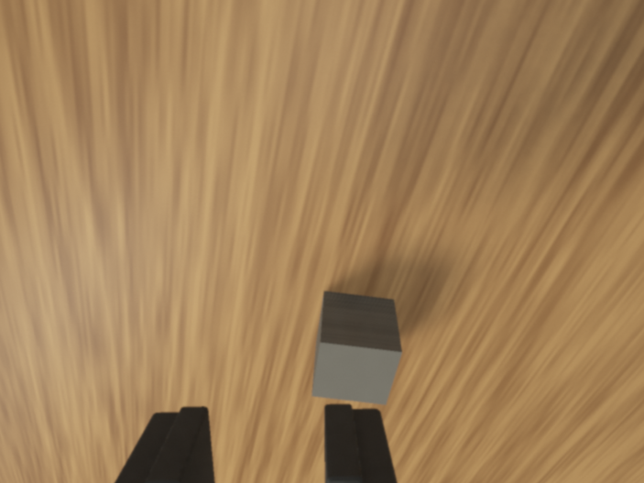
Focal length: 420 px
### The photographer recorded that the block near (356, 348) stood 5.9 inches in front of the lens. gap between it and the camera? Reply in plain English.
The depth is 5.9 inches.

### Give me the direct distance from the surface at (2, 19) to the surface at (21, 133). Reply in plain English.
Straight line: 1.4 inches.

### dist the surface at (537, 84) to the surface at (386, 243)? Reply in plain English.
It comes to 2.8 inches.

